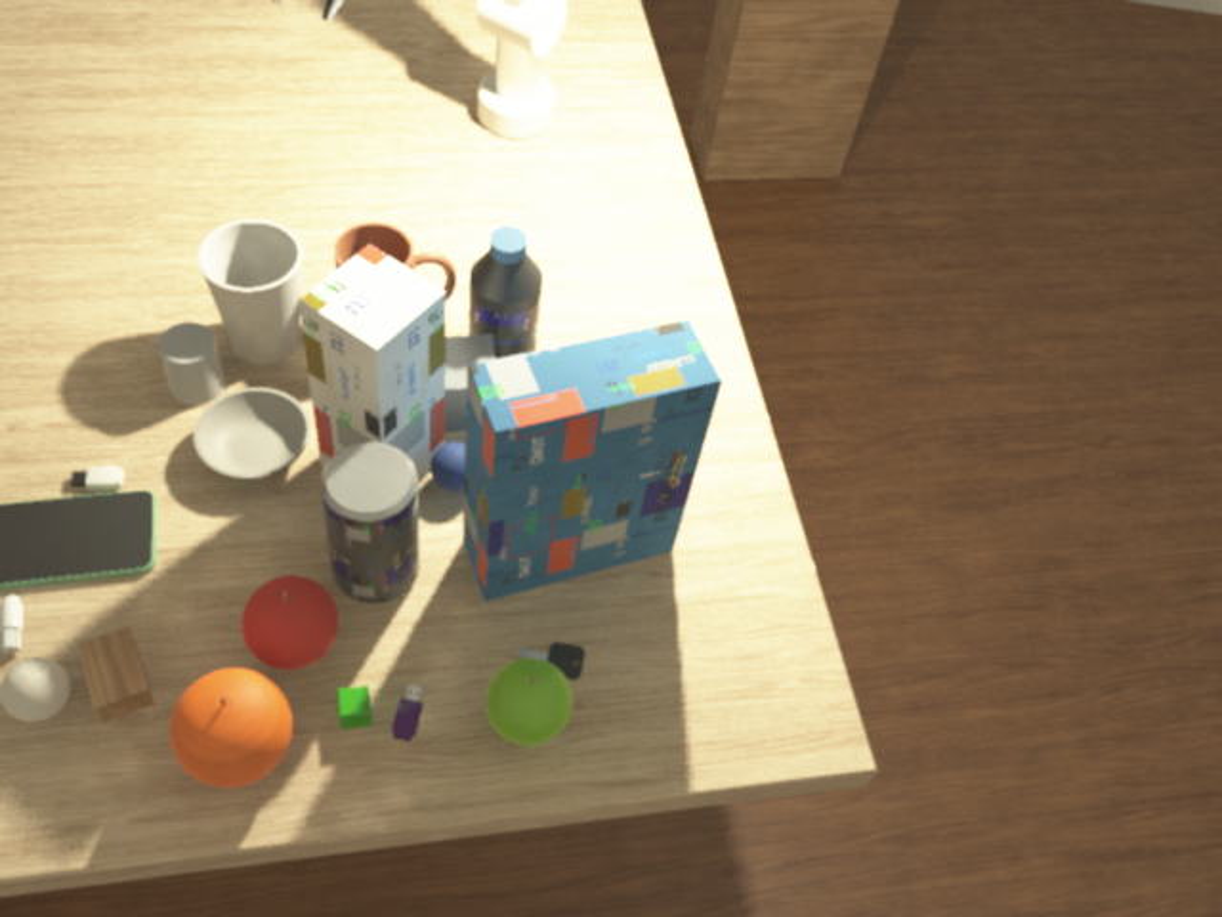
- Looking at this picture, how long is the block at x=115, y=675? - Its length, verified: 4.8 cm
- The answer is 4.8 cm.
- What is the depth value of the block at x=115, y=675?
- The depth is 68 cm.
